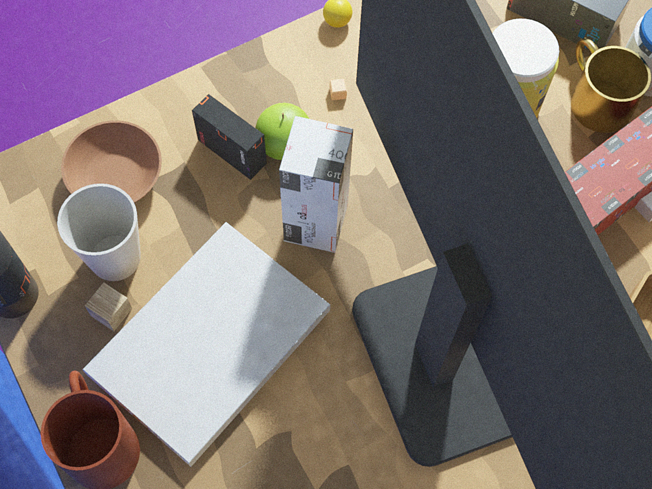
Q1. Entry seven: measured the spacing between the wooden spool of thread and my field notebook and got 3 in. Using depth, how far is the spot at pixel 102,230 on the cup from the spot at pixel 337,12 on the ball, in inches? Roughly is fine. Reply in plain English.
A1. Measured point to point, the spot at pixel 102,230 on the cup and the spot at pixel 337,12 on the ball are 17 in apart.

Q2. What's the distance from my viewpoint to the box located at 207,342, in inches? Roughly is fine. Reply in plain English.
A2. Relative to the camera, the box located at 207,342 sits at a depth of 45 in.

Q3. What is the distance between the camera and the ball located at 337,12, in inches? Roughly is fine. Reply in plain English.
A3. The distance between the lens and the ball located at 337,12 is 52 in.

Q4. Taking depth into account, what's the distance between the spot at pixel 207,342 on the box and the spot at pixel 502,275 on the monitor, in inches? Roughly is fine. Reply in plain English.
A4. Straight-line distance, the spot at pixel 207,342 on the box to the spot at pixel 502,275 on the monitor: 16 in.

